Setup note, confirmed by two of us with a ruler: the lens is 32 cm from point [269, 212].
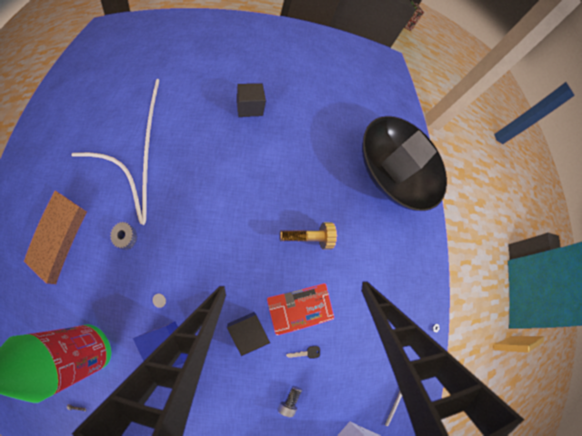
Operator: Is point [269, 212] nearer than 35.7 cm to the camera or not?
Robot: Yes
